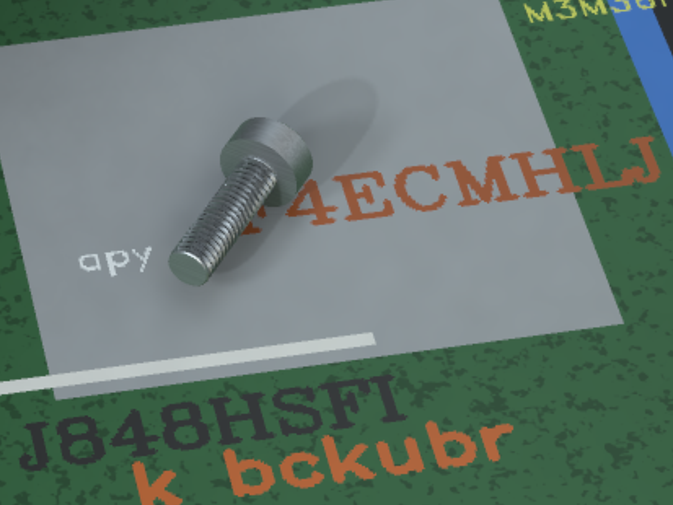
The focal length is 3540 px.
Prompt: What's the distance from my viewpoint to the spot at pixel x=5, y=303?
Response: Maybe 380 millimetres.

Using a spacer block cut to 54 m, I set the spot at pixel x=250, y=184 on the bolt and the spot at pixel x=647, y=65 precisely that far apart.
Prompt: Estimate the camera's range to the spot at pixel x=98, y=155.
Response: 397 millimetres from the camera.

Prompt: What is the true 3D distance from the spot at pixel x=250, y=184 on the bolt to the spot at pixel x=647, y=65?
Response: 54 m can't be right. It looks like about 54 millimetres.

